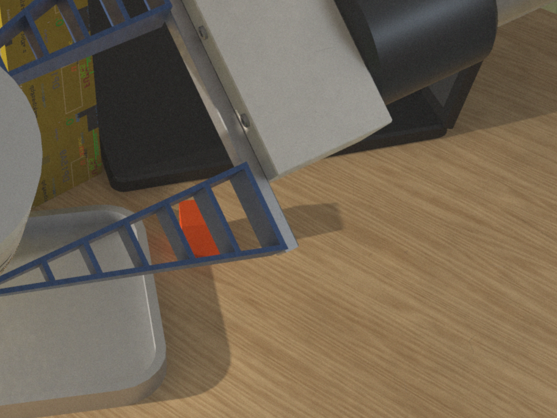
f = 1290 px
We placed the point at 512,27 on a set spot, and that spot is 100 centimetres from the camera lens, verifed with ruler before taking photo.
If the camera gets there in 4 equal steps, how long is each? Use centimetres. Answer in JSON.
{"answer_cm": 25}
